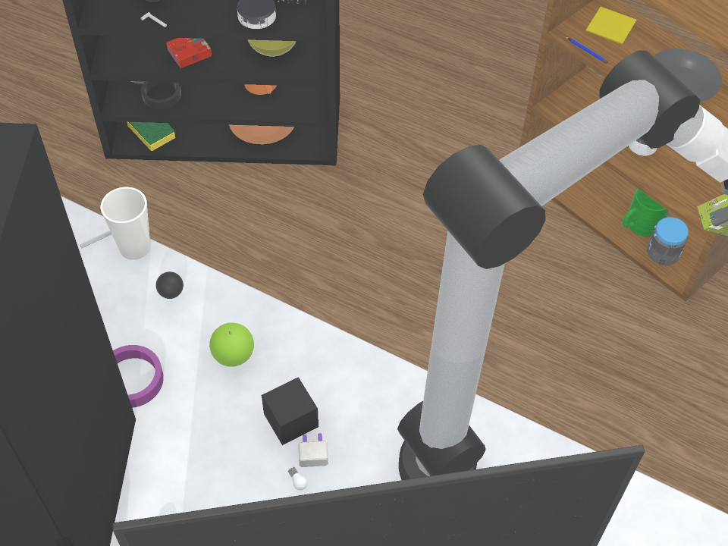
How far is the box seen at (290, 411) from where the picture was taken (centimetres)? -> ~157.7 cm
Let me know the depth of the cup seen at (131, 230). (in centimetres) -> ~172.2 cm
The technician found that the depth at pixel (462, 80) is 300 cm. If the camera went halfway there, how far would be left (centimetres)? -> 150 cm
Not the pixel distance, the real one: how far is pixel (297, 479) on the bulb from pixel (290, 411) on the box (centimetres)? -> ~9.6 cm
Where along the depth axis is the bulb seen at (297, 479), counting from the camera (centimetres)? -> ~156.5 cm
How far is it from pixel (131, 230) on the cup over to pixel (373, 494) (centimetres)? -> ~76.3 cm
